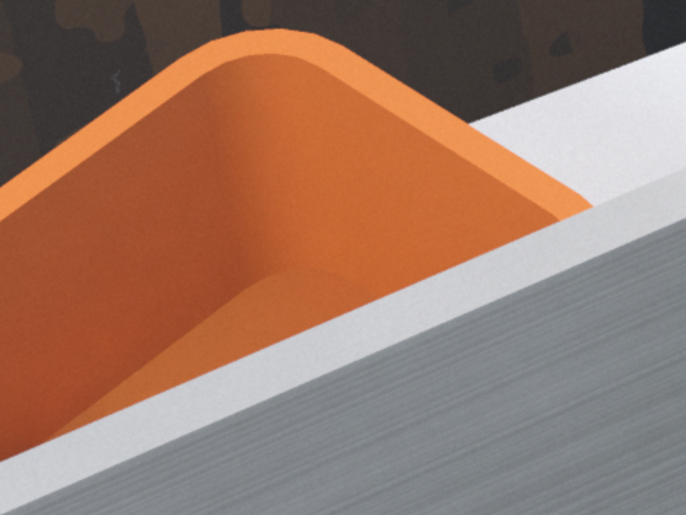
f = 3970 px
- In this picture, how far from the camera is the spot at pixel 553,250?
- 20 in
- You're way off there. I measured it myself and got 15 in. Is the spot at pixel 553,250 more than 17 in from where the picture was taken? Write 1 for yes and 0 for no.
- 0
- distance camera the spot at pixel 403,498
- 15 in
